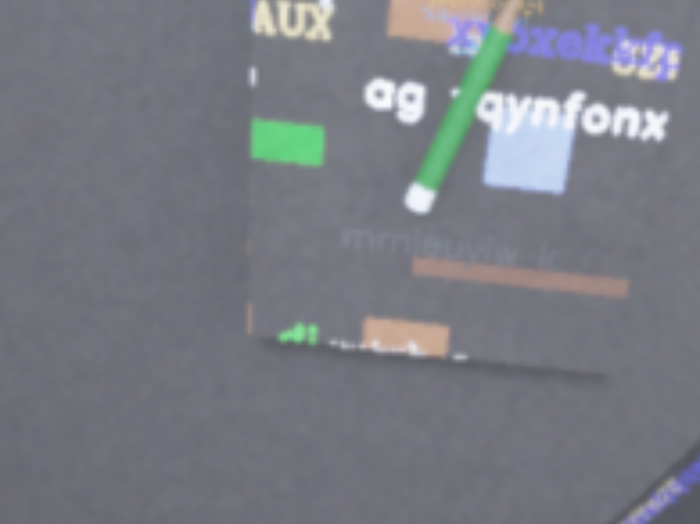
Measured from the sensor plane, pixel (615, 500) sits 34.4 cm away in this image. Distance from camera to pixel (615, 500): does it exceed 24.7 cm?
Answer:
Yes
